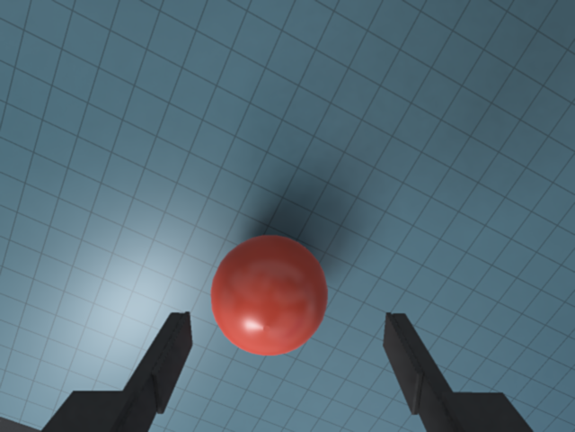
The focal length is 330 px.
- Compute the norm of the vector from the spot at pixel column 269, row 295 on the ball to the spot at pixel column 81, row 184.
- 4.7 inches
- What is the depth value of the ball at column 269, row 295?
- 5.2 inches
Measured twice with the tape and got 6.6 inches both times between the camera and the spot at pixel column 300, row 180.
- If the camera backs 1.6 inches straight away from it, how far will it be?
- 8.2 inches
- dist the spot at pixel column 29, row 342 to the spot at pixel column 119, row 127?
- 5.6 inches
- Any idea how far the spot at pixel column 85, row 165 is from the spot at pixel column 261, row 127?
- 3.6 inches
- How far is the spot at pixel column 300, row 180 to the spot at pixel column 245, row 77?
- 2.2 inches
